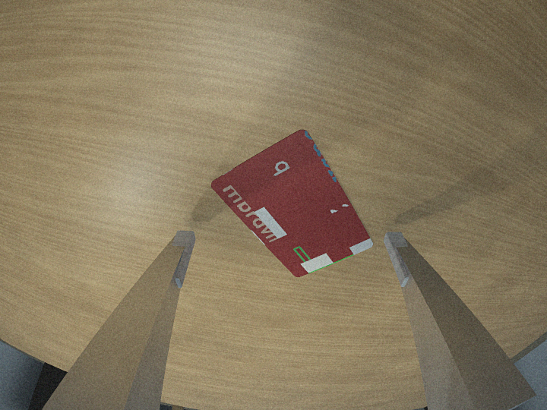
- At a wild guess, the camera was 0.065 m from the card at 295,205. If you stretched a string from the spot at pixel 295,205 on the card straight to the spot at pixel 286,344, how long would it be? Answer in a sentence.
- As the crow flies, the spot at pixel 295,205 on the card to the spot at pixel 286,344 is 0.164 m.
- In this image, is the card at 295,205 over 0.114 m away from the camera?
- yep
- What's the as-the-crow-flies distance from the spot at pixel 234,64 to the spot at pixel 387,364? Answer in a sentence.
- A straight line from the spot at pixel 234,64 to the spot at pixel 387,364 would be 0.352 m long.
